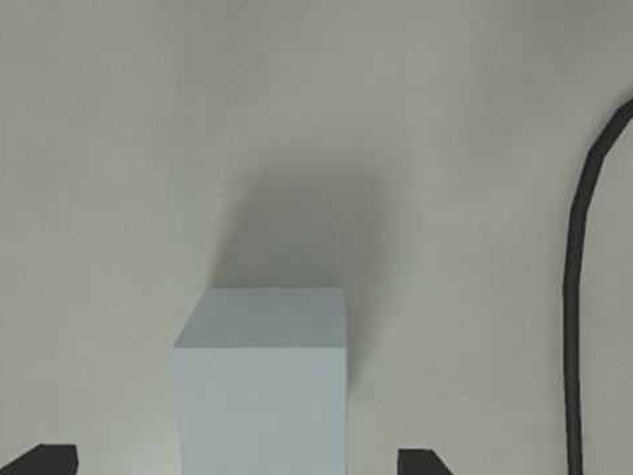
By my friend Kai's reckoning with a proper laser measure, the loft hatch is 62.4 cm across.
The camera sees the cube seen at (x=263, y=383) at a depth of 13.1 cm.
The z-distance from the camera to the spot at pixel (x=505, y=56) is 14.8 cm.
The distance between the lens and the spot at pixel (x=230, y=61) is 15 cm.
